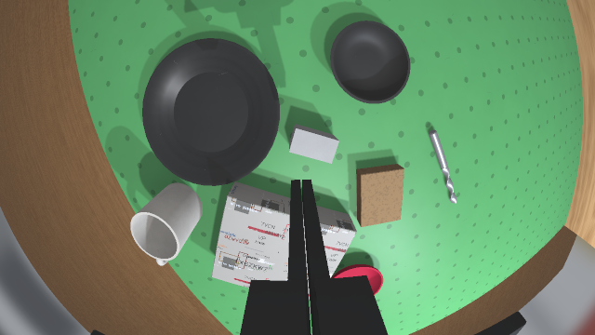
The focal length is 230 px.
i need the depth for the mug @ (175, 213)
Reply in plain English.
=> Its depth is about 224 millimetres.
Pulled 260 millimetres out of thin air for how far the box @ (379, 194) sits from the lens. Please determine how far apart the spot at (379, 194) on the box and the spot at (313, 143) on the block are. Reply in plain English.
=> It's about 109 millimetres.
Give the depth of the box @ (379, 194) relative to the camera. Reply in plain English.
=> 269 millimetres from the camera.
